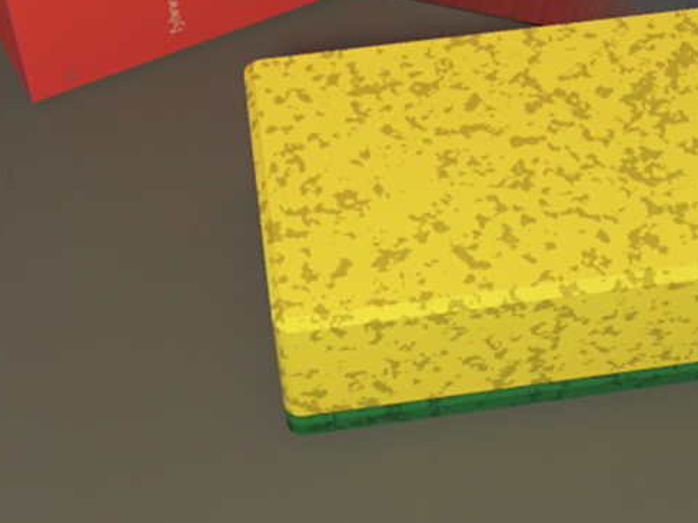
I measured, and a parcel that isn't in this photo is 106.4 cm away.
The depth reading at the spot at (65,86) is 45.4 cm.
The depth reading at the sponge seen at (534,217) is 37.7 cm.
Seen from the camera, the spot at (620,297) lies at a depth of 37 cm.
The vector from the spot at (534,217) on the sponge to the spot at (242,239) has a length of 7.7 cm.
